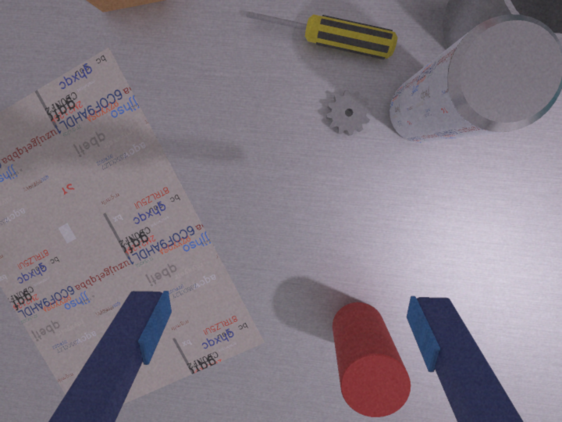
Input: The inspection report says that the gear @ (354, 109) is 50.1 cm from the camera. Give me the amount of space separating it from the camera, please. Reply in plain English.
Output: The distance from the camera to the gear @ (354, 109) is 50.1 cm.
